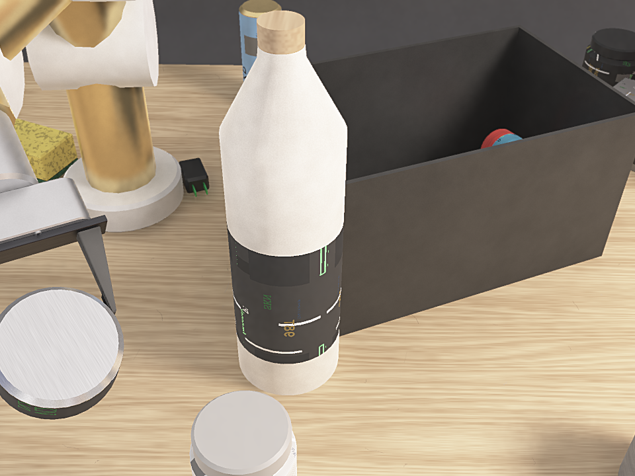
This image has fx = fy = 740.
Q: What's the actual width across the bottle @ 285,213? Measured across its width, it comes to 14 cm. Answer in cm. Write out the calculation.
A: Actual size ≈ 14.0 cm (as stated)
There's nothing to calculate: the width is 14.0 cm.
